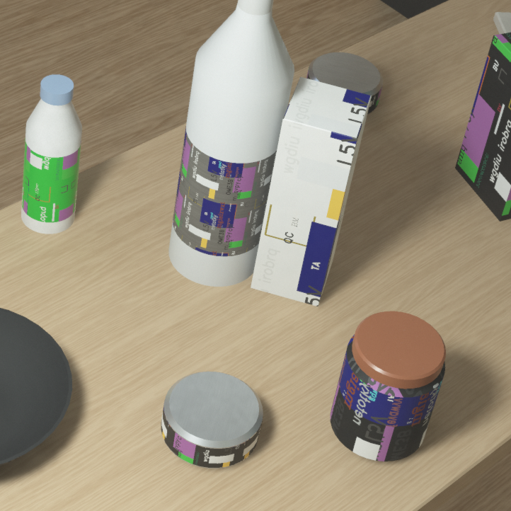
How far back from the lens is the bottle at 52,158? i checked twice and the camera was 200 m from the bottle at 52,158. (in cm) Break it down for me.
200 m can't be right, so I'll go by the picture.
Physical size ≈ 5.1 cm
Endpoints: (25, 152), (79, 156)
Size in the image = √((79 − 25)² + (156 − 152)²) = 54 px
Focal length ≈ 1520 px
Depth = focal length × physical size / size in the image = 1520 × 5.1 / 54 = 143.6 cm
